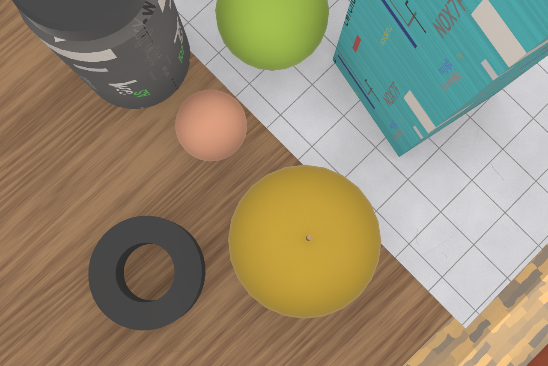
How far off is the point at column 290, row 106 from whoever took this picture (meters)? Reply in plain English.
I'd estimate 0.366 metres.
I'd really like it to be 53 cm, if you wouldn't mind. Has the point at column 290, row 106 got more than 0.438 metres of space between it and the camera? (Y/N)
N.
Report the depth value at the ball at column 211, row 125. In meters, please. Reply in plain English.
Close to 0.325 metres.
